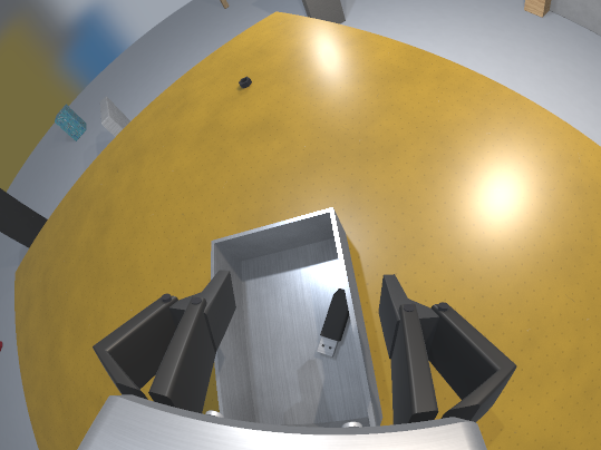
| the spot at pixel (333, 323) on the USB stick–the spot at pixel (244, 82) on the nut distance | 13.2 inches |
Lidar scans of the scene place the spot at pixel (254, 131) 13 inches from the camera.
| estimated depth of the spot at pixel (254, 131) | 13 inches |
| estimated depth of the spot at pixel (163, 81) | 77.4 inches |
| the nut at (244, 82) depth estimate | 14.8 inches |
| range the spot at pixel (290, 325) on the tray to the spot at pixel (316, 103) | 9.6 inches |
